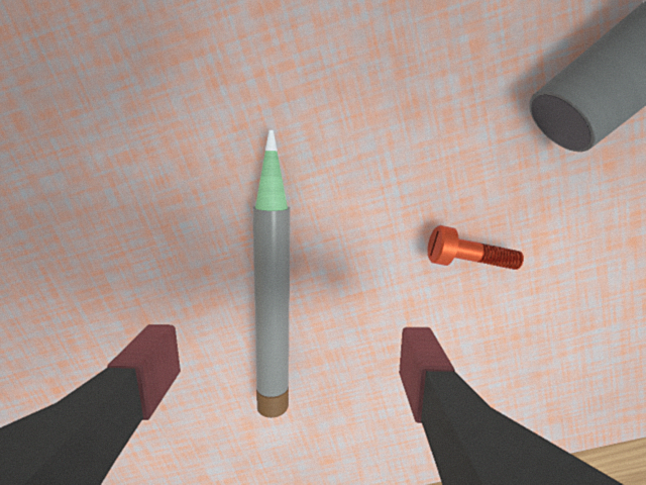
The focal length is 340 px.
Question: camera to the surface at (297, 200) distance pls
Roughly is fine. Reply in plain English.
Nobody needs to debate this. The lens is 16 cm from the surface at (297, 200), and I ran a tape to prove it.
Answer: It's 16 cm.

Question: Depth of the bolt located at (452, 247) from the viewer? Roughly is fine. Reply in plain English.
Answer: Depth: 15 cm.

